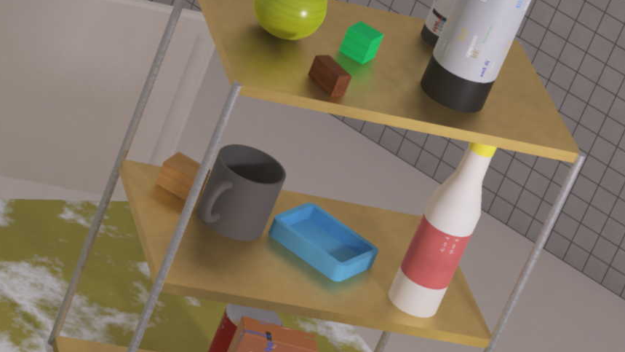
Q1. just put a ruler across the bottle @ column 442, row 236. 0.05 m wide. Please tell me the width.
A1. 0.05 m

